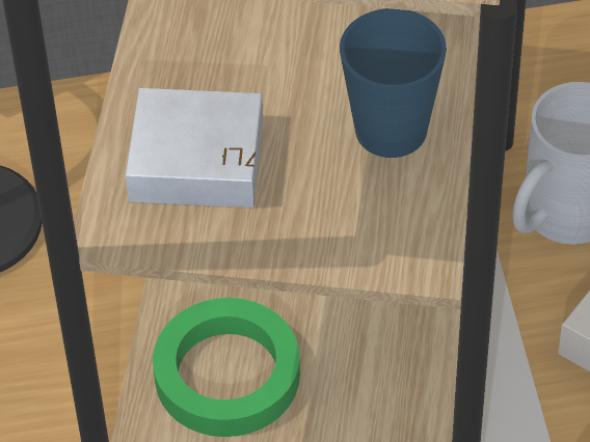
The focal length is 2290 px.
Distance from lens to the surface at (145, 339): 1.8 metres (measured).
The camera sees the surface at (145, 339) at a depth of 1.8 metres.
